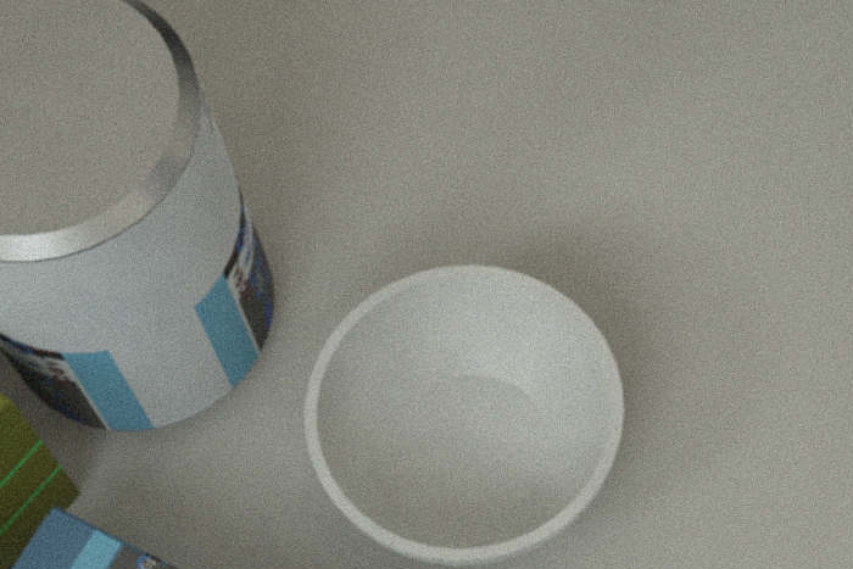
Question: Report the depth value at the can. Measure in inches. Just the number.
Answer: 17.1

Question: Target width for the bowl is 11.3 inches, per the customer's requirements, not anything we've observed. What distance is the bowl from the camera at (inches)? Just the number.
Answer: 20.8

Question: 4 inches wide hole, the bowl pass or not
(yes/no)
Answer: yes

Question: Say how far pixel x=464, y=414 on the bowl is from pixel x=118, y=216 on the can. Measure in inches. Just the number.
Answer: 4.9

